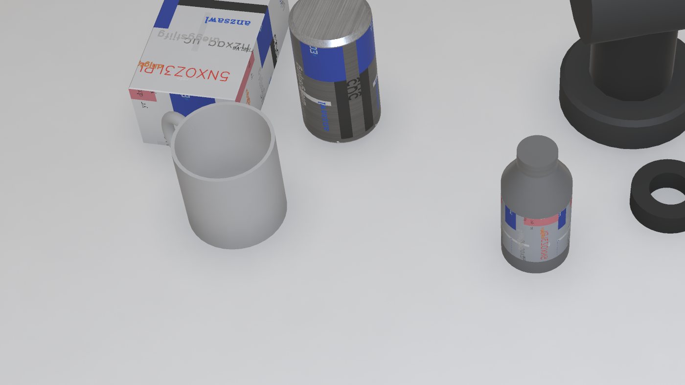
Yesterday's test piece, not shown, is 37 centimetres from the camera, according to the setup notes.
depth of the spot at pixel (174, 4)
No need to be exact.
Around 132 centimetres
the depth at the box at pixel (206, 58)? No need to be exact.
Around 128 centimetres
